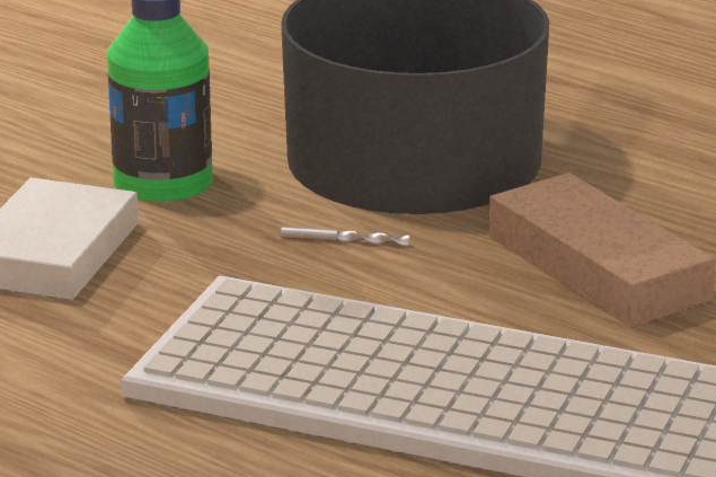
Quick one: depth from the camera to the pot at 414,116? 5.3 feet
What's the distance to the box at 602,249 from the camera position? 5.1 feet
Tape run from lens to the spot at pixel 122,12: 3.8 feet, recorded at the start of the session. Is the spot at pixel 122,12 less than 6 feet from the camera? Yes
